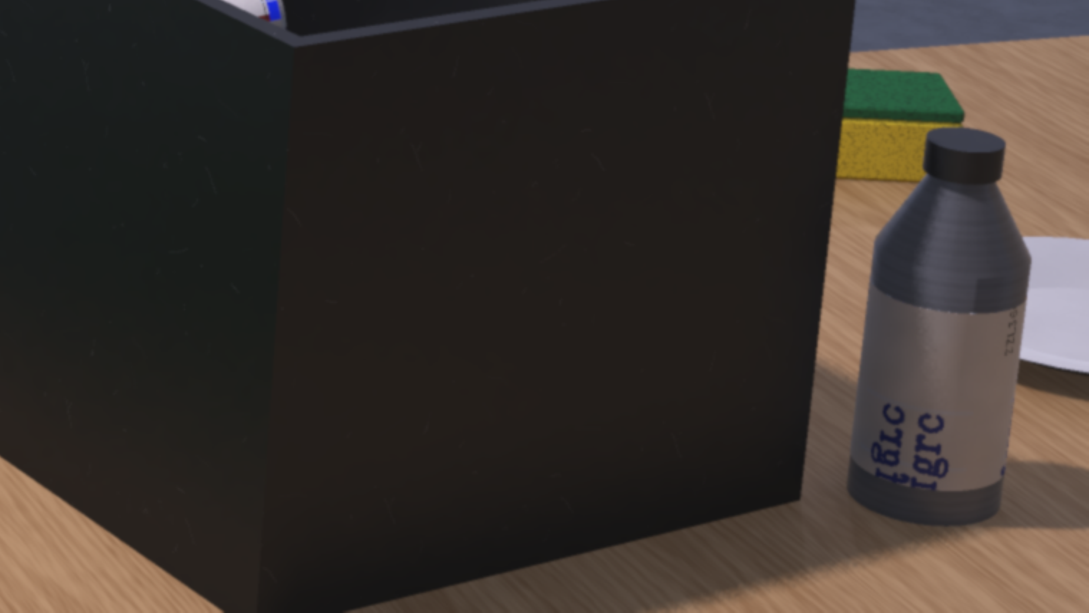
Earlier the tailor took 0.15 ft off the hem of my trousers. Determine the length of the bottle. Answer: Estimated 0.5 ft.
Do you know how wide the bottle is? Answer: Around 0.2 ft across.
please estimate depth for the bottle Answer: Looks like 5 ft.
